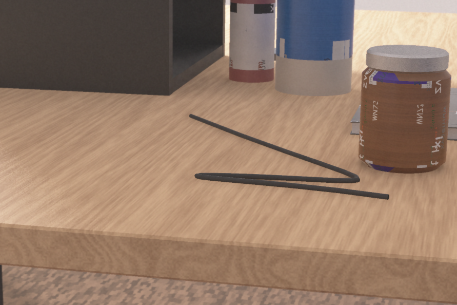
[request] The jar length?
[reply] 107 mm
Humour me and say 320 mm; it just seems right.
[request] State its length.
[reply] 107 mm
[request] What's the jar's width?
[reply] 72 mm
